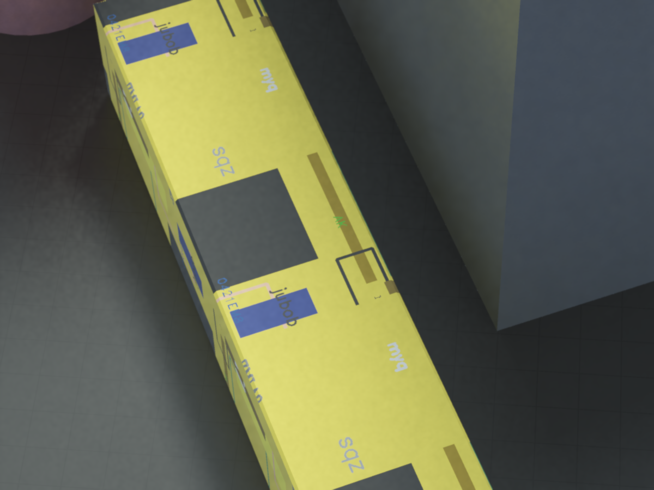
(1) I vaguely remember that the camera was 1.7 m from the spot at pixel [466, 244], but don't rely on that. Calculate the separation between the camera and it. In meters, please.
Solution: 0.596 m
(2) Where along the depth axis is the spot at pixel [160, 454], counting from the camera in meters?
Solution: 0.572 m
